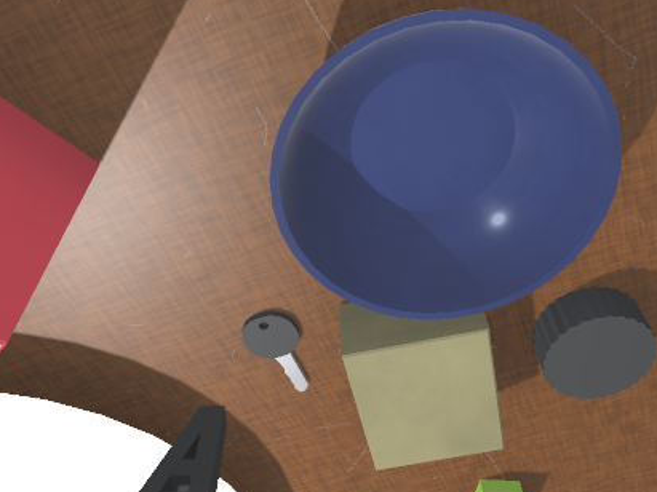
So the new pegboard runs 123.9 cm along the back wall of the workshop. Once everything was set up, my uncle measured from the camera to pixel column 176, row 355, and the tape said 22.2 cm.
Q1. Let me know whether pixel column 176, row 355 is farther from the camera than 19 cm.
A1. Yes.

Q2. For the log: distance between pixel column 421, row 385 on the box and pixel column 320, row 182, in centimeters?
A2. 6.5

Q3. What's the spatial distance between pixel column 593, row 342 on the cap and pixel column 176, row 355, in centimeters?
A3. 12.4

